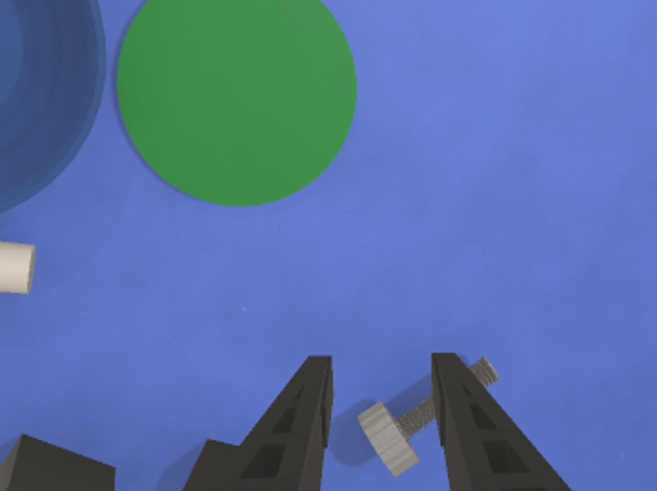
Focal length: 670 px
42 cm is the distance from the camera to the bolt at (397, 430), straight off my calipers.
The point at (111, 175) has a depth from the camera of 36 cm.
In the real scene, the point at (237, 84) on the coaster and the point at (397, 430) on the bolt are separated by 23 cm, point to point.
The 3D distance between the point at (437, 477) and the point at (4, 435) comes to 29 cm.
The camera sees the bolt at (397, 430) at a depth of 42 cm.
